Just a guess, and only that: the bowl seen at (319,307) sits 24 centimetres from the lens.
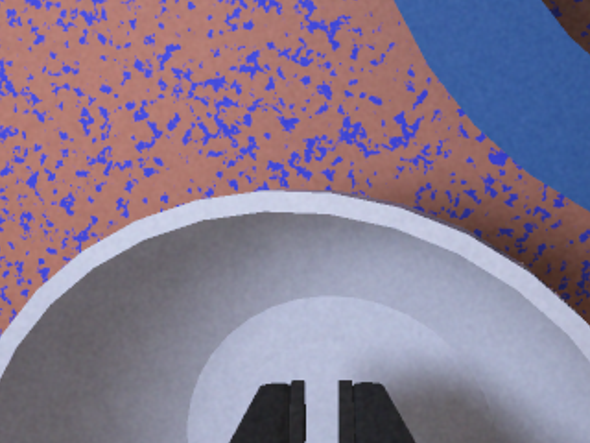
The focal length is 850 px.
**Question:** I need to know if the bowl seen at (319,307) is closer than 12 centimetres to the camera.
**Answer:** Nope

